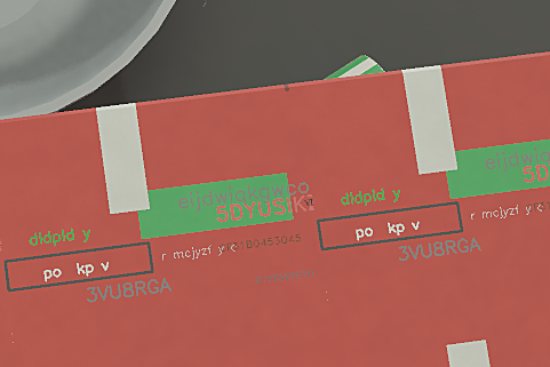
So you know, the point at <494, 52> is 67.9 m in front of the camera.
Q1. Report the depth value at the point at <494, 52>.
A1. I think there's been a mix-up: it looks like 67.9 cm, not 67.9 m.

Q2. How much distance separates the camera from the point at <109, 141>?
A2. about 37.7 cm

